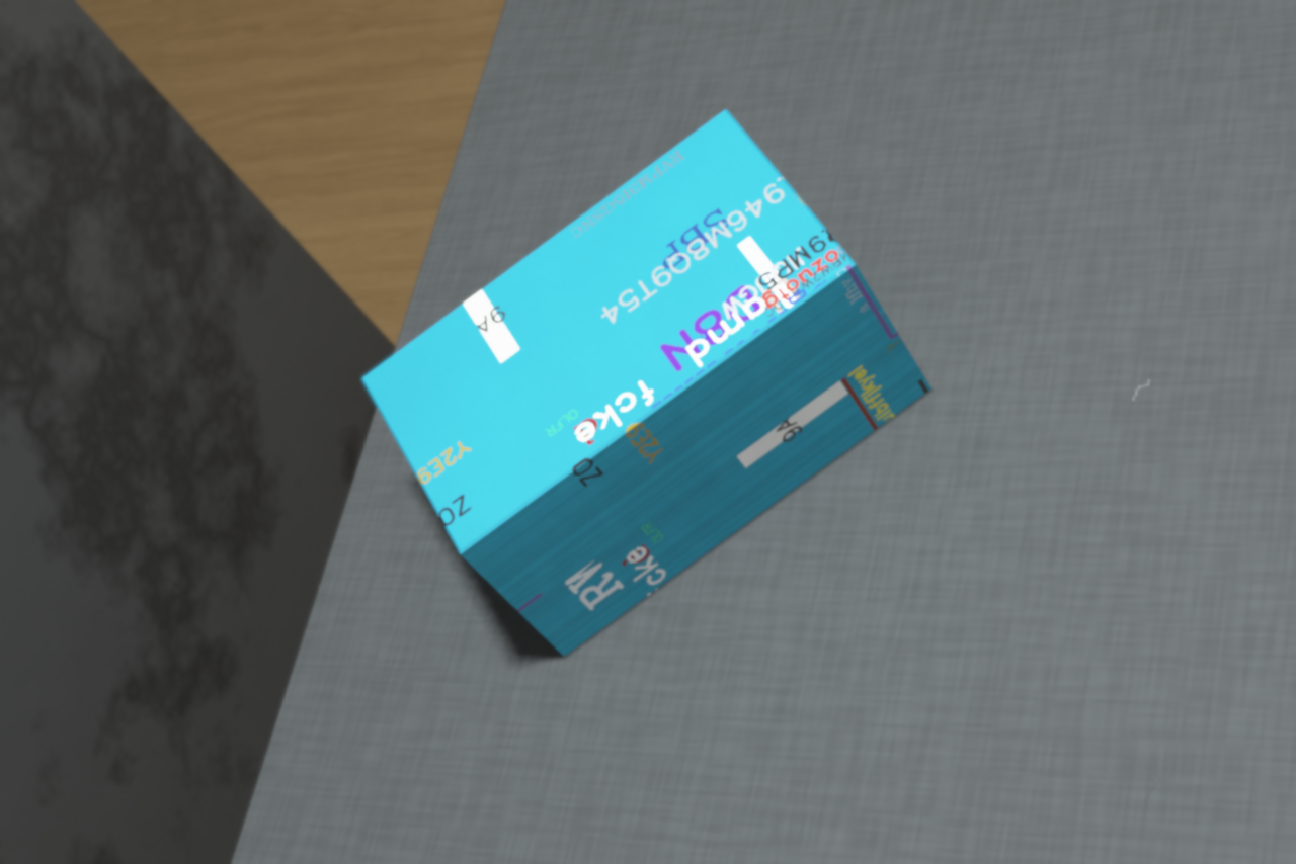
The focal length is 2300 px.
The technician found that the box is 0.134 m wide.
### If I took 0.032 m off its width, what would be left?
0.102 m.

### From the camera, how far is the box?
Approx. 0.636 m.

